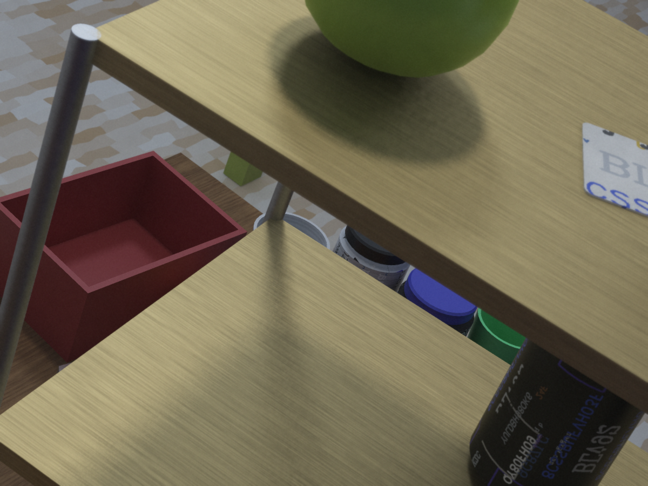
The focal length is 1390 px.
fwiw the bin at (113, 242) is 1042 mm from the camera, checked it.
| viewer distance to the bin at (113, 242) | 1042 mm. |
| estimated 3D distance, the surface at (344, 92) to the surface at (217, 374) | 156 mm. |
